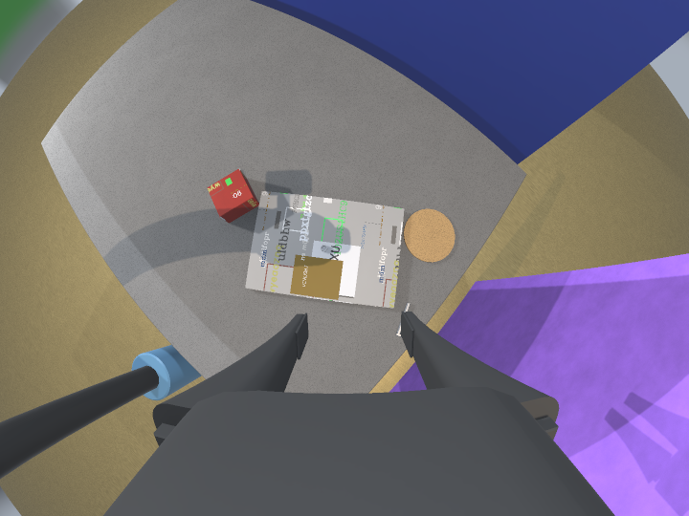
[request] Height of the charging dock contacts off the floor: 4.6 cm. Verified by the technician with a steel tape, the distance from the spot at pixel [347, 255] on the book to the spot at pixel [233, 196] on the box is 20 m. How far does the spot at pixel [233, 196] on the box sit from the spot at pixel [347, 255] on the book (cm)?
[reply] Roughly 20.2 cm. The 20 m figure must have the wrong number or unit.
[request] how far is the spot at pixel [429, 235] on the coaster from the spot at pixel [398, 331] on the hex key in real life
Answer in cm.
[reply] around 16.3 cm
